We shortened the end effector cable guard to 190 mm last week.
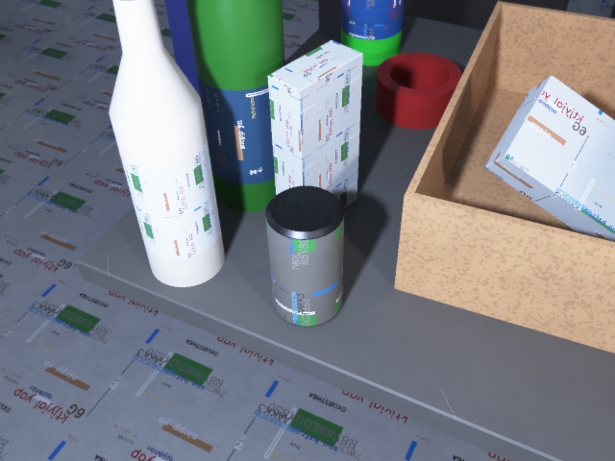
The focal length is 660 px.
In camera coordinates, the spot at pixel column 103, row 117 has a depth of 2030 mm.
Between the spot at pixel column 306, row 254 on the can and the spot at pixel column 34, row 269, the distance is 1219 mm.
